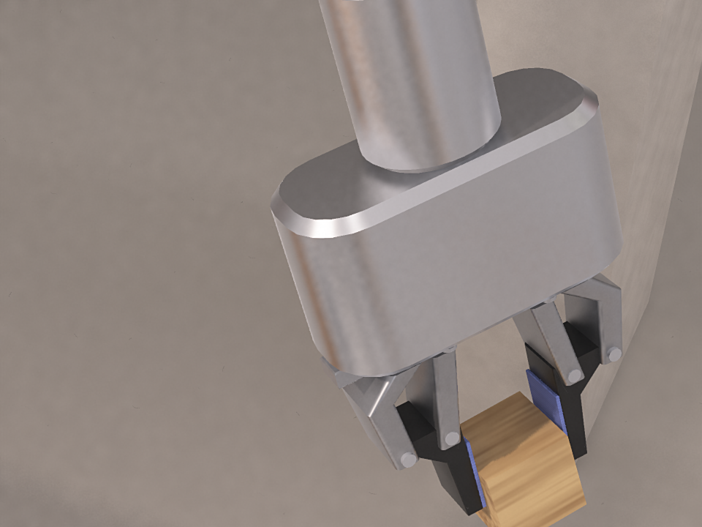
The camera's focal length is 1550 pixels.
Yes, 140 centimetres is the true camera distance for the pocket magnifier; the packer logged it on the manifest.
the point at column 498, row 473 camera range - 48.1 centimetres
